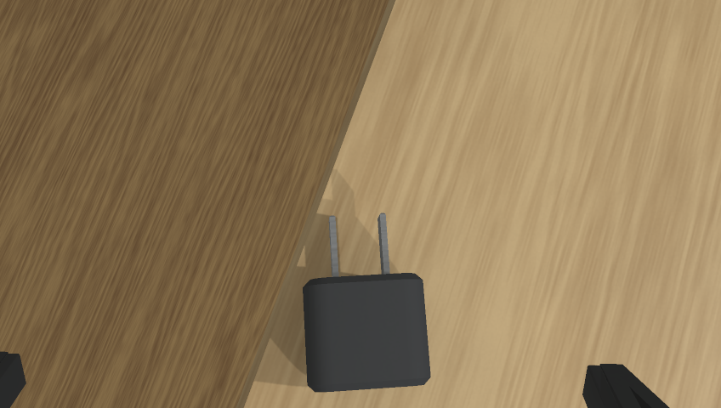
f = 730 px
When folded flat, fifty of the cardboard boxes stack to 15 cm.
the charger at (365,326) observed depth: 17 cm
